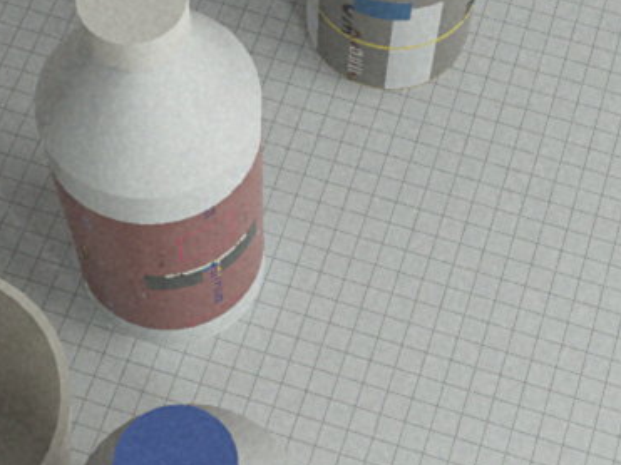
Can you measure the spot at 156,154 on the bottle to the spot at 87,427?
14 cm
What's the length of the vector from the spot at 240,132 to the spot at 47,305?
14.3 cm
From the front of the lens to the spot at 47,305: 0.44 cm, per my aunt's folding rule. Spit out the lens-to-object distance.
That 0.44 cm doesn't fit this picture. I'd estimate 52.7 cm.
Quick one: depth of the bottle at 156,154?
40.7 cm
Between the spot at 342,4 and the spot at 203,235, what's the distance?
12.6 cm
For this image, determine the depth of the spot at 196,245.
45 cm
